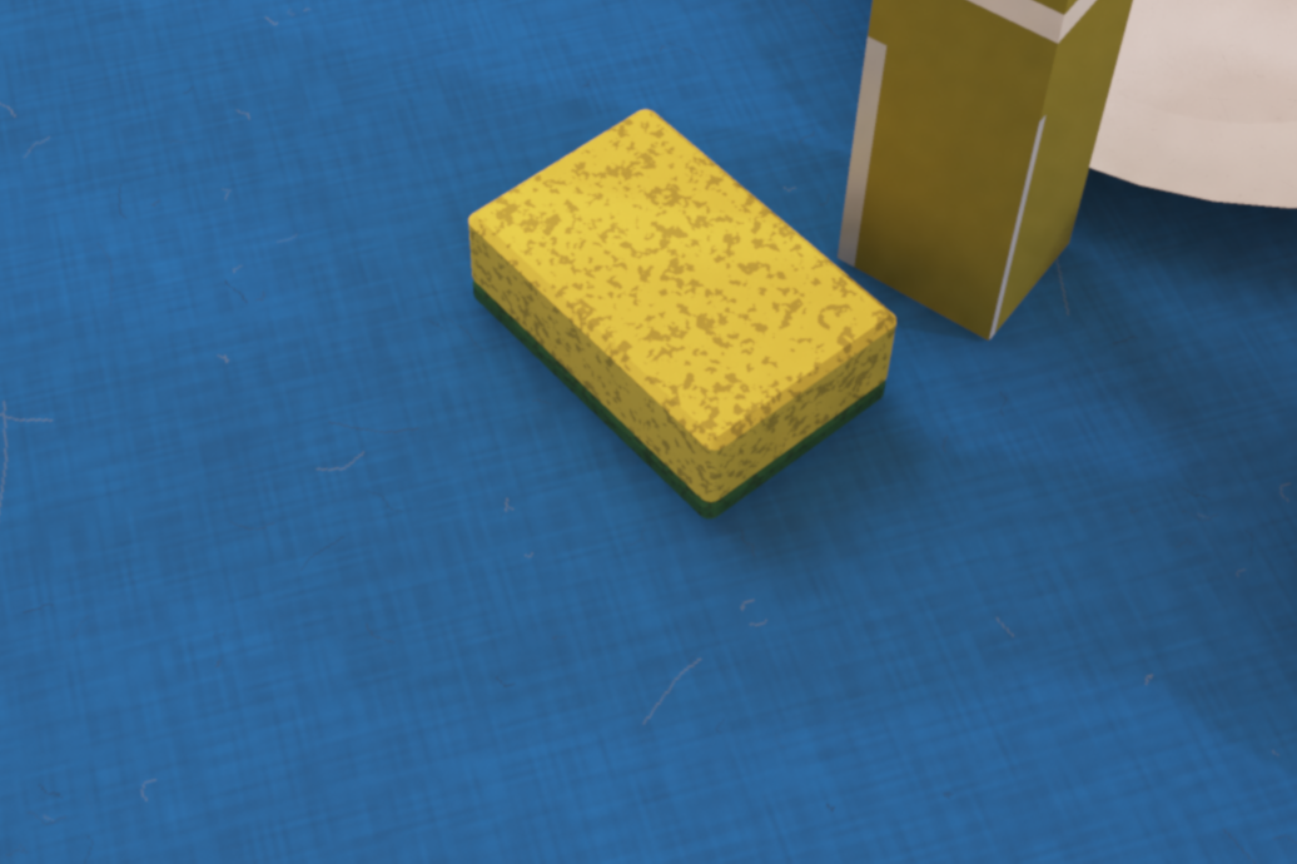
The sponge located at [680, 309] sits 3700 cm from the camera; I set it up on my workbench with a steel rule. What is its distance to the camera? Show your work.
3700 cm can't be right, so I'll go by the picture.
Real span ≈ 9.2 cm
Edges: (543, 170), (822, 440)
Span in pixels = √((822 - 543)² + (440 - 170)²) = 388 px
Focal length ≈ 2200 px
Depth = focal length × real span / span in pixels = 2200 × 9.2 / 388 = 52.2 cm
